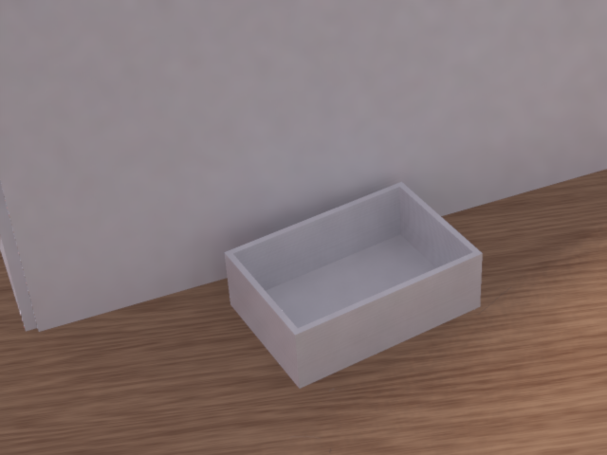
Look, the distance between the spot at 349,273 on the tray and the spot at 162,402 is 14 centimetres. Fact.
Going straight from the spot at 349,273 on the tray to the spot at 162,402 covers 14 centimetres.
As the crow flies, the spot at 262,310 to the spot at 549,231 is 19.6 centimetres.
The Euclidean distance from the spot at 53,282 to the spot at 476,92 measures 26.6 centimetres.
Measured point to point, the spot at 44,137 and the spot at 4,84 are 3.8 centimetres apart.
